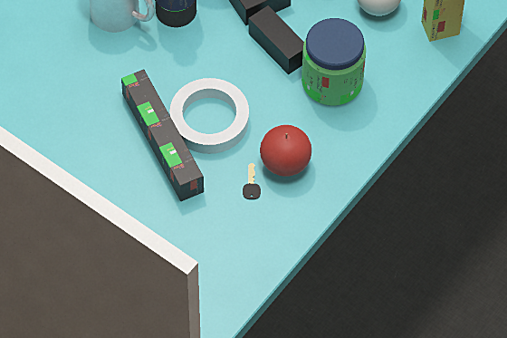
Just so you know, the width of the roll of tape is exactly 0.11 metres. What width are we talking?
0.11 metres
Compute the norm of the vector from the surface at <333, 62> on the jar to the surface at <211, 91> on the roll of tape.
0.2 metres
